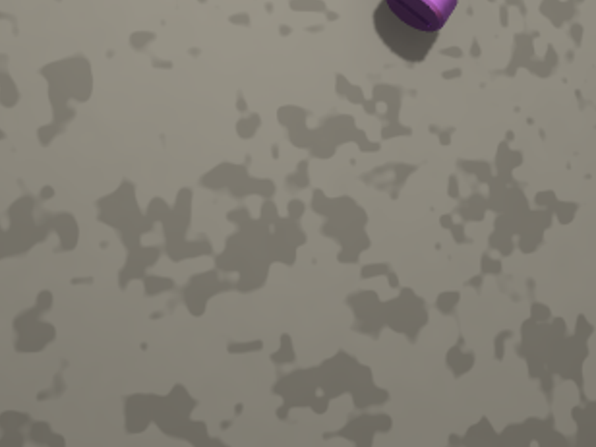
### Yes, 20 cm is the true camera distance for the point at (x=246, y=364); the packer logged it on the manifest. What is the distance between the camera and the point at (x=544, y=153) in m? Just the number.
0.224

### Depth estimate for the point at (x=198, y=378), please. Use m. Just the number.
0.197

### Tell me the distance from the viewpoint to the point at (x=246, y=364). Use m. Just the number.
0.2

